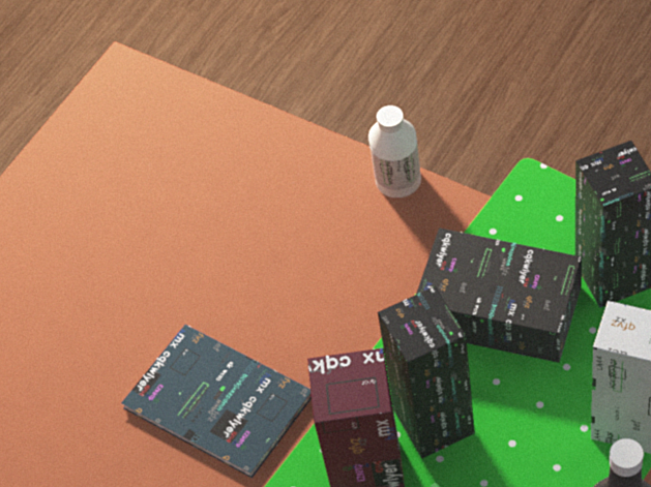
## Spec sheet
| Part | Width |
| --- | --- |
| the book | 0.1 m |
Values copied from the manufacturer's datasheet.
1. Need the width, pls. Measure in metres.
0.1 m
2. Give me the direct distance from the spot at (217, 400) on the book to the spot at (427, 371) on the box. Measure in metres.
0.25 m
